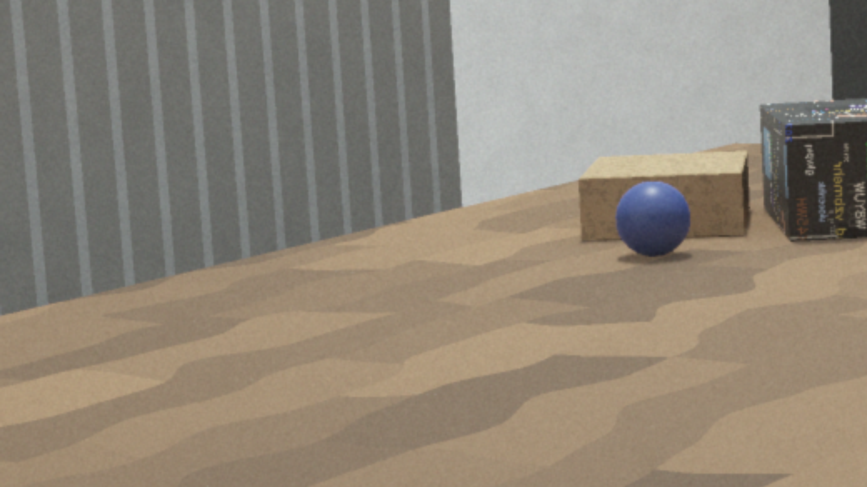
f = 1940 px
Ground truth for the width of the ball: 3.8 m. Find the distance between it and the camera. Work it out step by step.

3.8 m can't be right, so I'll go by the picture.
Real size ≈ 3.8 cm
Endpoints: (616, 219), (689, 219)
Size in pixels = 689 - 616 = 73 px
Depth = focal length × real size / size in pixels = 1940 × 3.8 / 73 = 101.0 cm
